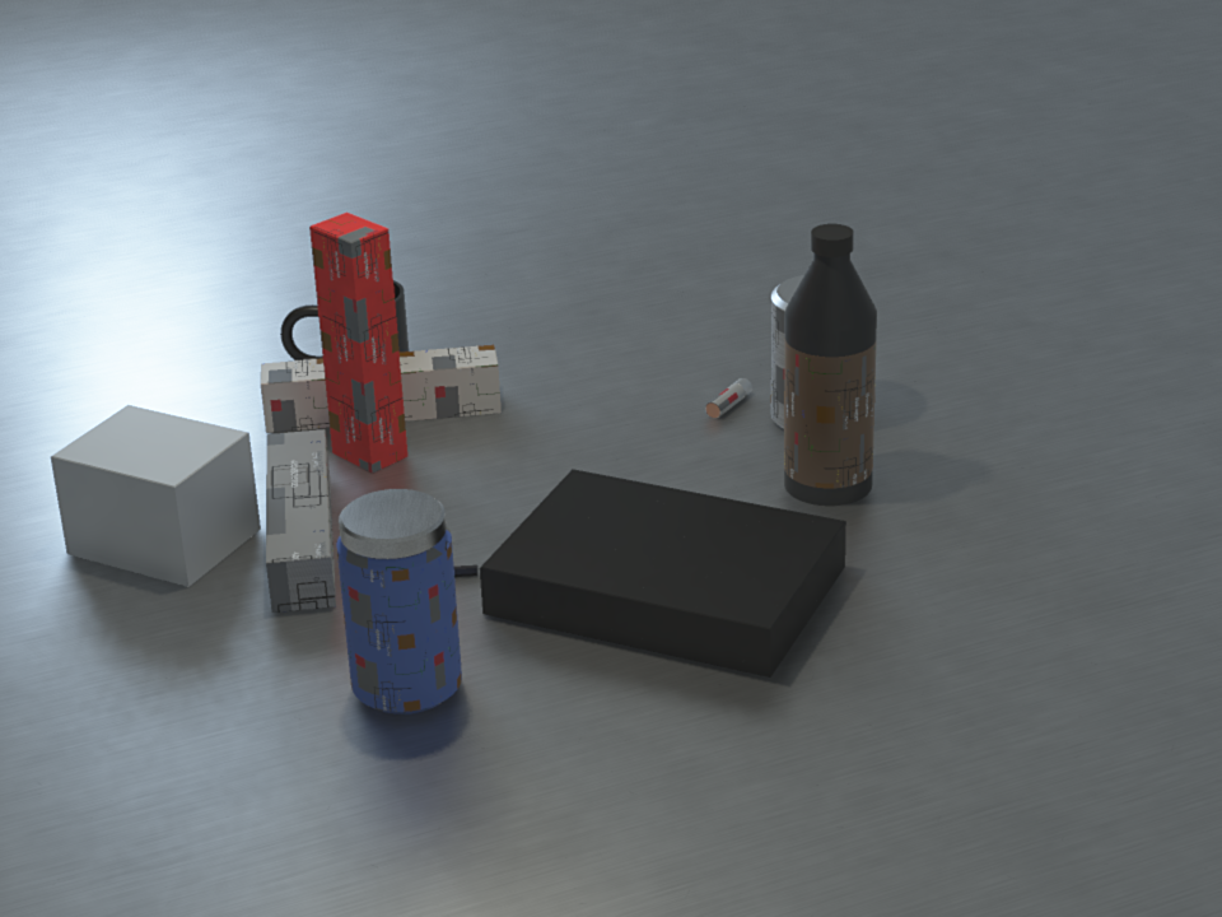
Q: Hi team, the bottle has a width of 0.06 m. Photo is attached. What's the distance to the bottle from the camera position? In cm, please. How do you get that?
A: Real size = 6.0 cm (from the question)
Endpoints: (784, 364), (875, 364)
Size in pixels = 875 - 784 = 91 px
Focal length ~ 2250 px
Distance from the camera = focal length * real size / size in pixels = 2250 * 6.0 / 91 = 148.4 cm
